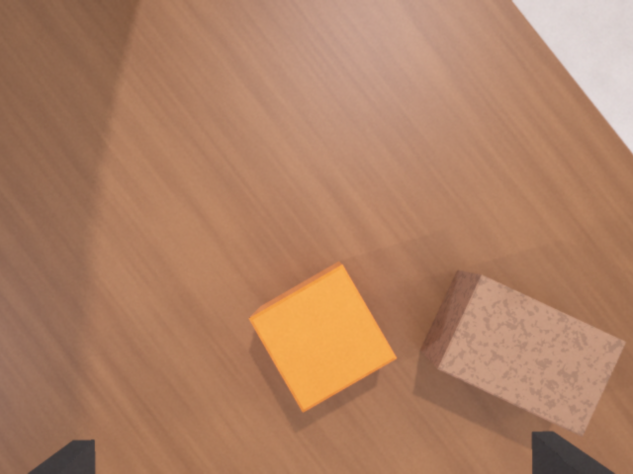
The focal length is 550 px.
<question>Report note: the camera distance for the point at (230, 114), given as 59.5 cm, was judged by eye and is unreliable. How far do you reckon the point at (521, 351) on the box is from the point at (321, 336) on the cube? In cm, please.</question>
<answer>9.1 cm</answer>
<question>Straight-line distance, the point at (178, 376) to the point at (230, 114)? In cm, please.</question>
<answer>14.6 cm</answer>
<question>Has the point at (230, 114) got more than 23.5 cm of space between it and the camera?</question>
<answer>yes</answer>
